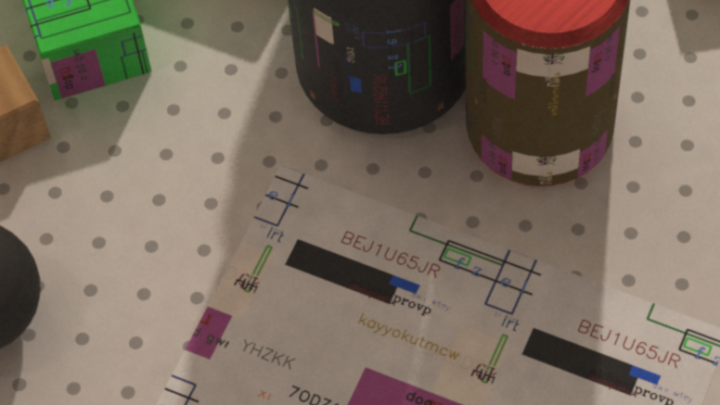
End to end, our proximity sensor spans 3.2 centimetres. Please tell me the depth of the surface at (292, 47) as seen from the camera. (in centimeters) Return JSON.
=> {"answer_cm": 100.6}
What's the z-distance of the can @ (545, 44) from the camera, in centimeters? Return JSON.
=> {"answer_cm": 86.2}
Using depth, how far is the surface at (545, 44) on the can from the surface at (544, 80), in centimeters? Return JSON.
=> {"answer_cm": 2.5}
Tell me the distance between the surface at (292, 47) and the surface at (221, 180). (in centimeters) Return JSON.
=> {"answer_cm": 7.5}
